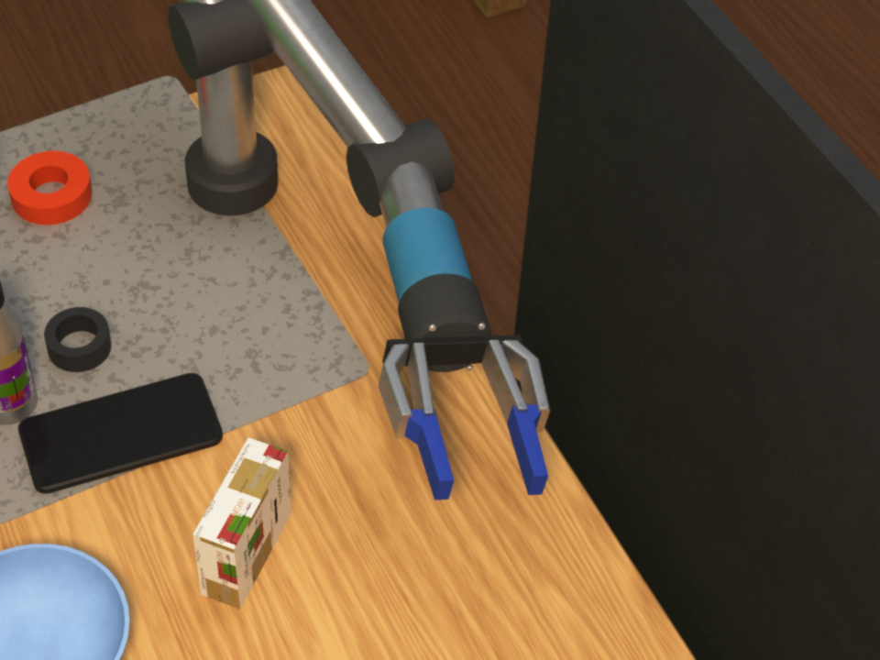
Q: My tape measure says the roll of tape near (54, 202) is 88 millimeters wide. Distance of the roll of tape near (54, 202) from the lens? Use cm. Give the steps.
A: Actual size = 8.8 cm, as given
Edge pixels: (10, 196), (89, 179)
Apparent size = sqrt((89 - 10)^2 + (196 - 179)^2) = 81 px
Focal length: about 1700 px
Depth = focal length * actual size / apparent size = 1700 * 8.8 / 81 = 184.7 cm
